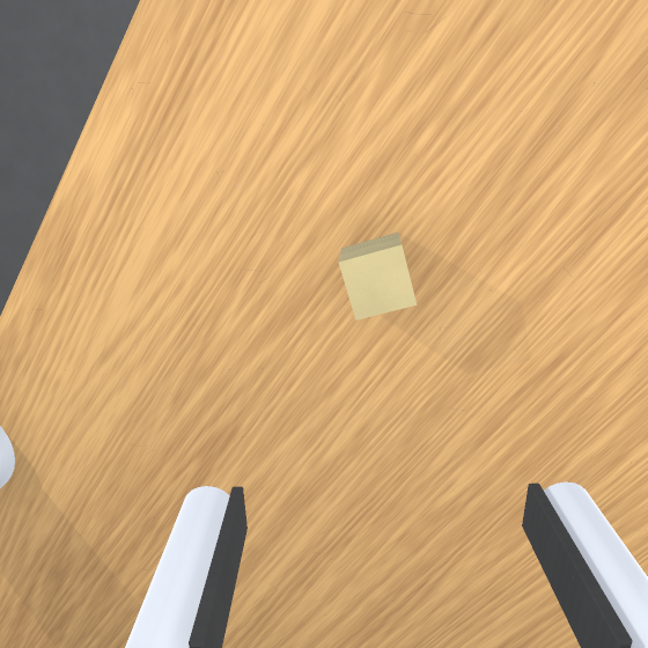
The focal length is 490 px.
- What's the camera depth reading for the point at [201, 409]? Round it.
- About 35cm.
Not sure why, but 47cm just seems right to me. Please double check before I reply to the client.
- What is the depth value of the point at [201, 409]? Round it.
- About 35cm.
